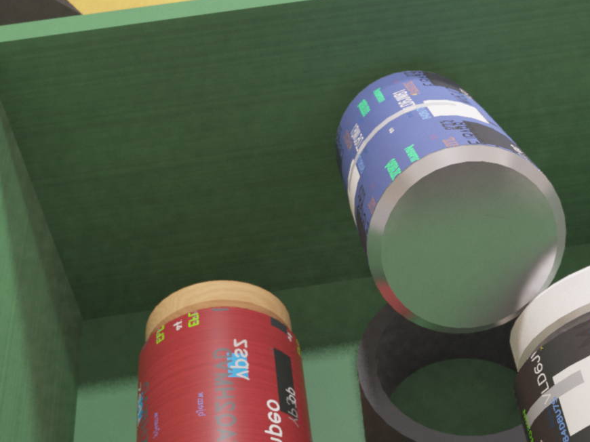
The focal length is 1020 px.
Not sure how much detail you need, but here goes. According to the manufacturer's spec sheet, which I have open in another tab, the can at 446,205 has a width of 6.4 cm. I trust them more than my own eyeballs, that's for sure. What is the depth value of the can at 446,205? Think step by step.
True span ≈ 6.4 cm (from the question)
Edge pixels: (369, 268), (509, 138)
Span in the image = sqrt((509 - 369)^2 + (268 - 138)^2) = 191 px
Distance from the camera = focal length * true span / span in the image = 1020 * 6.4 / 191 = 34.2 cm
